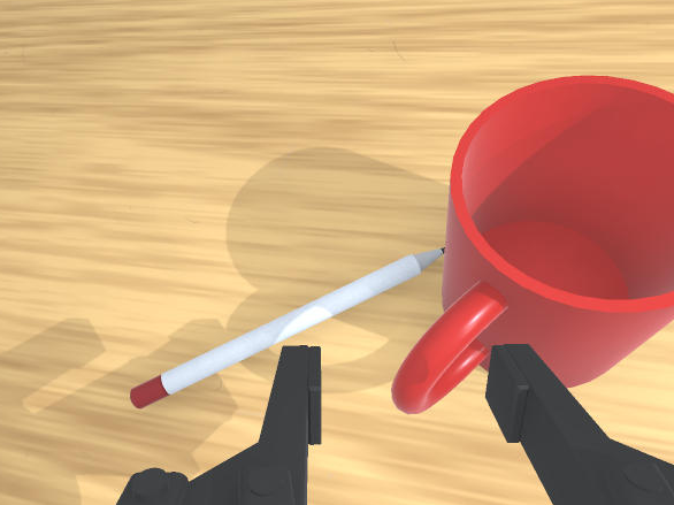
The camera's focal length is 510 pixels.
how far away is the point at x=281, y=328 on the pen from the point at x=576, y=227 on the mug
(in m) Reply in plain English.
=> It comes to 0.123 m.
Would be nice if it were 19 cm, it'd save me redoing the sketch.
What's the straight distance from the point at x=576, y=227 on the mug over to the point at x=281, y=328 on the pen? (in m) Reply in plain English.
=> 0.123 m
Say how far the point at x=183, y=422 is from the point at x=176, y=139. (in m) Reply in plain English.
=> The distance is about 0.146 m.
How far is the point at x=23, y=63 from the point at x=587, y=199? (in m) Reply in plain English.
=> The distance is about 0.334 m.
